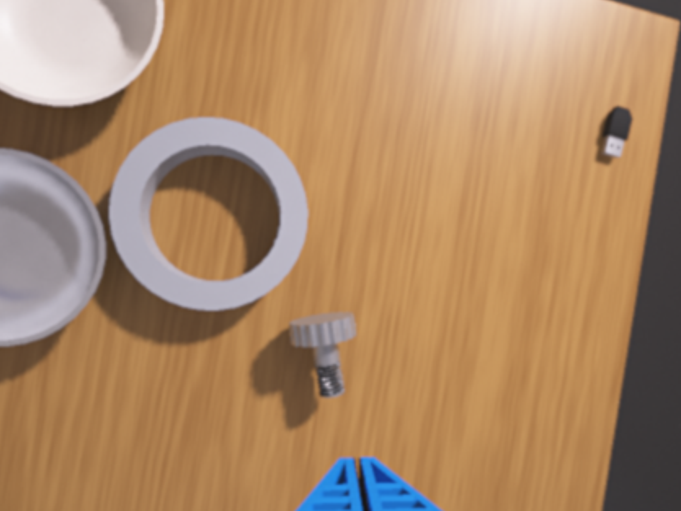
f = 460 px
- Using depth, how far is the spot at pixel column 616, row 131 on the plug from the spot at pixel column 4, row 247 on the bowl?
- 38.7 centimetres
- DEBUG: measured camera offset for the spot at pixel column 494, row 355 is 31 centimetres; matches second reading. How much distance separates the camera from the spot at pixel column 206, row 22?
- 27.9 centimetres
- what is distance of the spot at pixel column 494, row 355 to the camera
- 31 centimetres
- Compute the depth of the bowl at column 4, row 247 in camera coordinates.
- 25.4 centimetres
